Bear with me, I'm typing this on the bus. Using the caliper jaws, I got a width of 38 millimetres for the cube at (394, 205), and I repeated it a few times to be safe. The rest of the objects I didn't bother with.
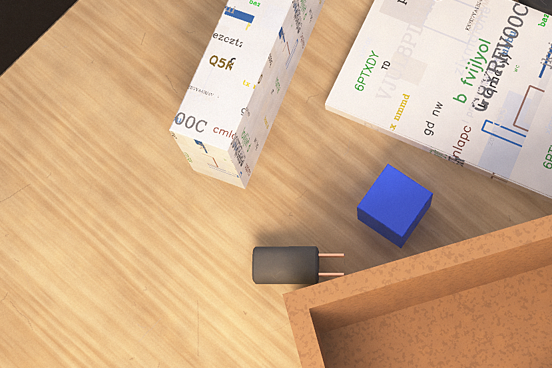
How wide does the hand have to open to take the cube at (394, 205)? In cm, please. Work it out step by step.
Real size = 3.8 cm (your figure)
No estimate is needed, so the answer is 3.8 cm.
